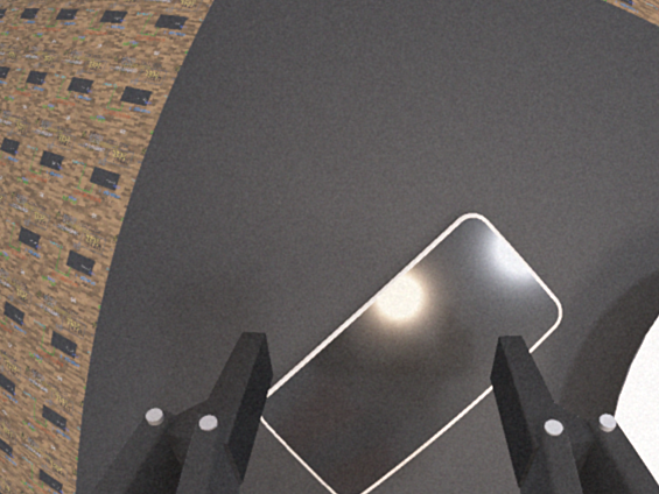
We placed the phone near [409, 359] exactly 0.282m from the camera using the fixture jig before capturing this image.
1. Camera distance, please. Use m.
0.282
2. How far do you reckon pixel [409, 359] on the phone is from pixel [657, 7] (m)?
2.168
